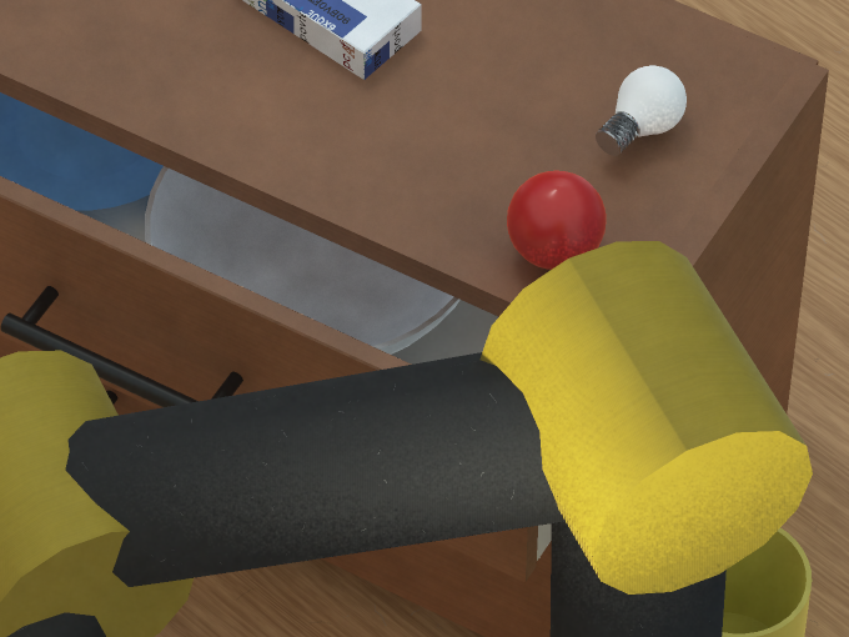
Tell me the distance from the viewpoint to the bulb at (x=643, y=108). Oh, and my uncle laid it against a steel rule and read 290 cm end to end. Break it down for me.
290 cm can't be right, so I'll go by the picture.
Physical size ≈ 4.4 cm
Edge pixels: (628, 144), (667, 70)
Size in pixels = √((667 - 628)² + (144 - 70)²) = 84 px
Focal length ≈ 4490 px
Depth = focal length · physical size / size in pixels = 4490 · 4.4 / 84 = 235.2 cm
